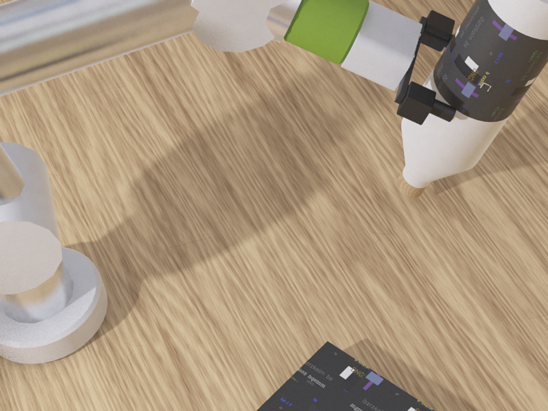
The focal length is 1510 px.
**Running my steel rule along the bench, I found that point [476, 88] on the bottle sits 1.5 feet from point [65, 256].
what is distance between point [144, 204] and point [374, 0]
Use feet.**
1.3

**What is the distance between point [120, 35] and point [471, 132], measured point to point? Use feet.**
1.1

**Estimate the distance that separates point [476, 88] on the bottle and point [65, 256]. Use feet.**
1.5

